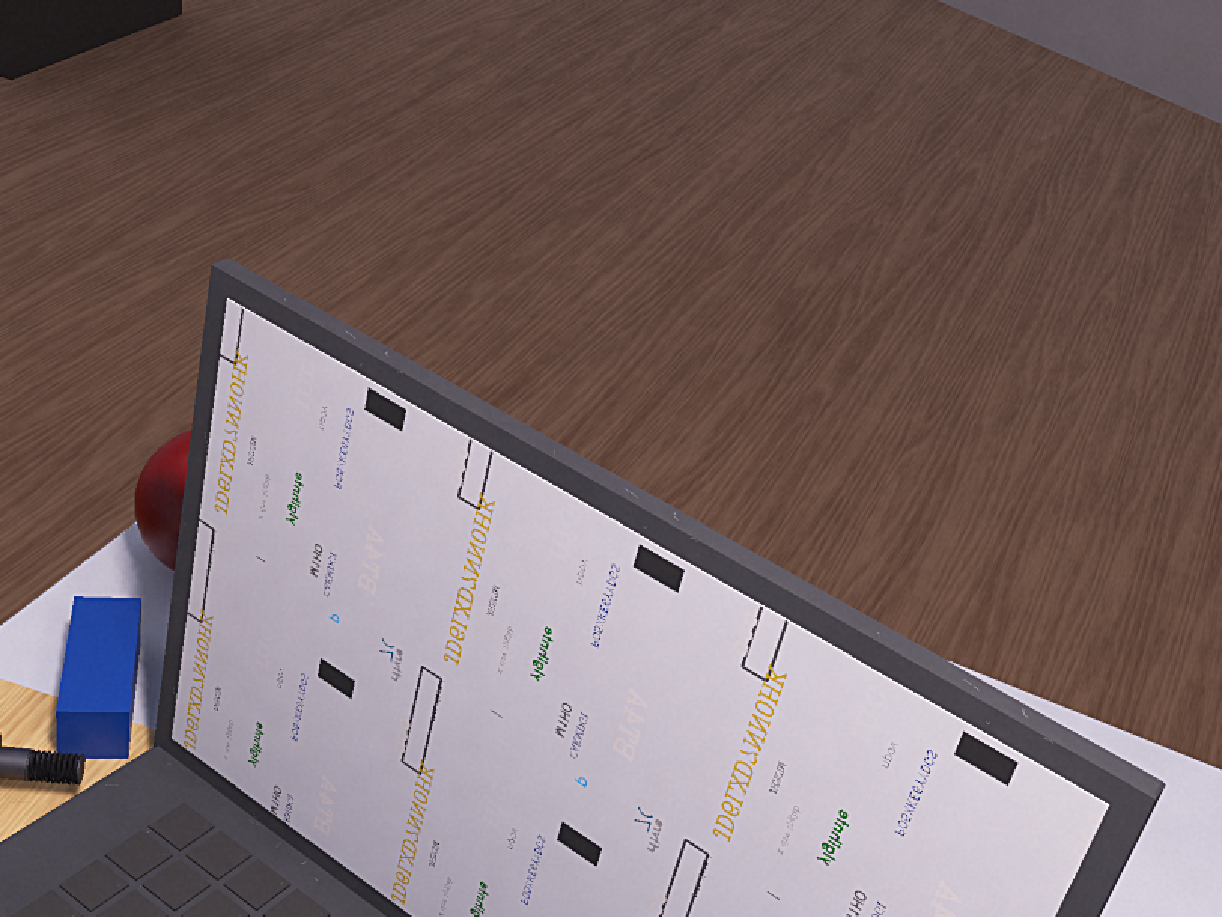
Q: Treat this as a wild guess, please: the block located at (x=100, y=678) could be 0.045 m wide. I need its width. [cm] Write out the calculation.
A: Distance ~ 62.8 cm
Edge pixels: (63, 673), (136, 680)
Span in pixels = sqrt((136 - 63)**2 + (680 - 673)**2) = 73 px
Focal length ~ 1660 px
Actual span = distance * span in pixels / focal length = 62.8 * 73 / 1660 = 2.8 cm
